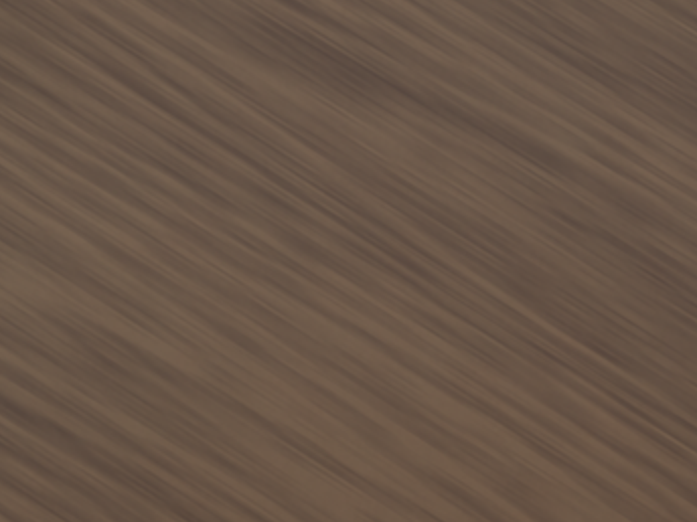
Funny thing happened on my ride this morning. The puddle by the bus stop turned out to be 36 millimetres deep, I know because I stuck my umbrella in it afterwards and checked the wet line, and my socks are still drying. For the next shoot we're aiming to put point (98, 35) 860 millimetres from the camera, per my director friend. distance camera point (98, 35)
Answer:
~711 millimetres
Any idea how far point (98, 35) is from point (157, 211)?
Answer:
~47 millimetres
